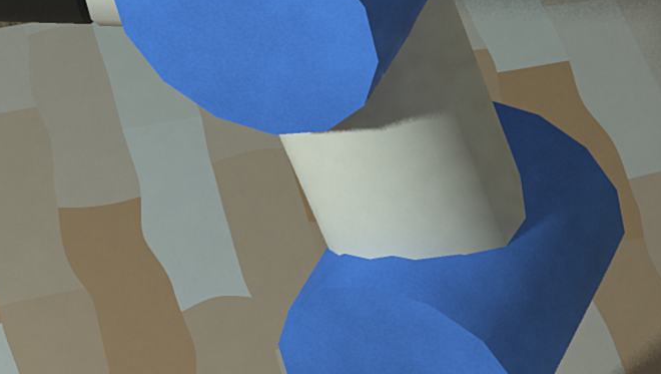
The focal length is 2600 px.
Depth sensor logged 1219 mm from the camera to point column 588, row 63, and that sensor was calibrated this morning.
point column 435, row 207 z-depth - 817 mm
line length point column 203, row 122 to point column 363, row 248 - 373 mm
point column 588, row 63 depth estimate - 1219 mm
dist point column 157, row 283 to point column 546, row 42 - 234 mm
